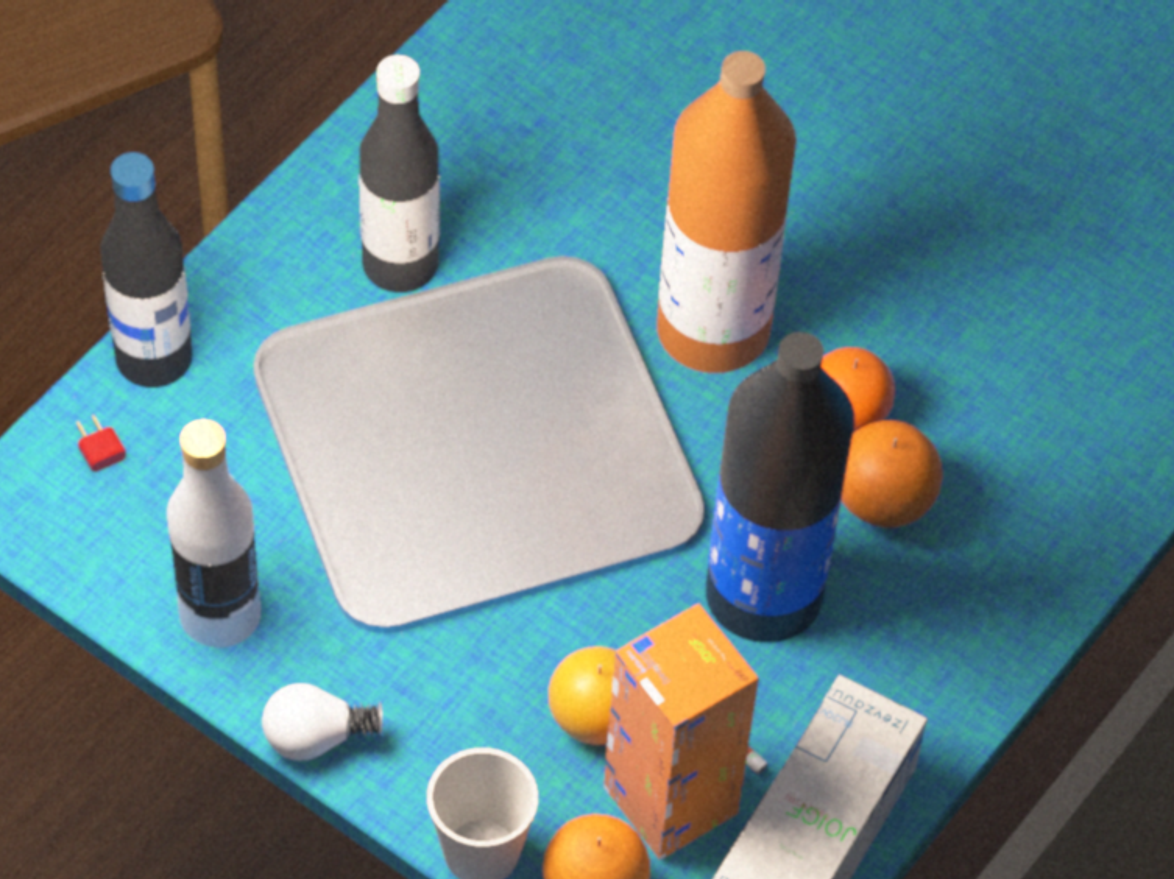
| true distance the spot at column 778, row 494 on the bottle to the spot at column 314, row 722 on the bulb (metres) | 0.4 |
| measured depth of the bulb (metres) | 2.6 |
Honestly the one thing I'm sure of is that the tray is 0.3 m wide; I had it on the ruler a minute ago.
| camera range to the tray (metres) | 2.9 |
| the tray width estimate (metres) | 0.3 |
